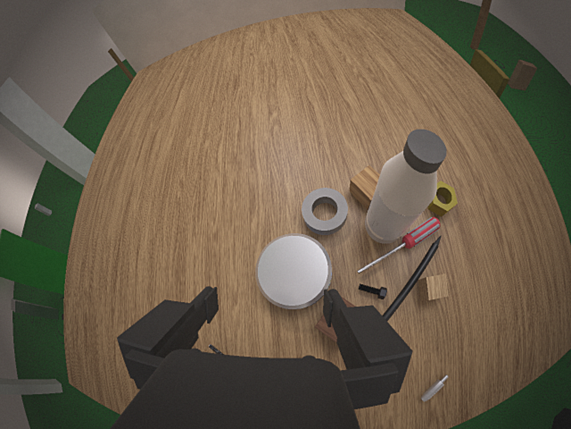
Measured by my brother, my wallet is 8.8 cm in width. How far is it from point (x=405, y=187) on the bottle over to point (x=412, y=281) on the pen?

13.7 cm.

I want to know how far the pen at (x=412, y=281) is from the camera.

22.9 cm.

